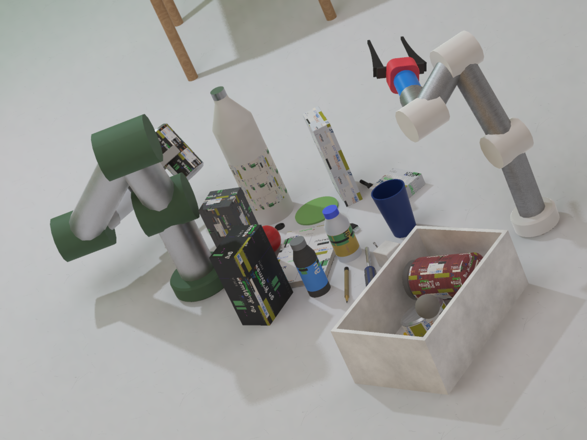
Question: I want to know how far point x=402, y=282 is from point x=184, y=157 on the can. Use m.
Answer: About 0.7 m.

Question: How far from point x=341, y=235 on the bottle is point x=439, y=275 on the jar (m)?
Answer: About 0.4 m.

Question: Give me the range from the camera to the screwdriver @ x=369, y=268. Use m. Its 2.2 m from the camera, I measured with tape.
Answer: 2.2 m.

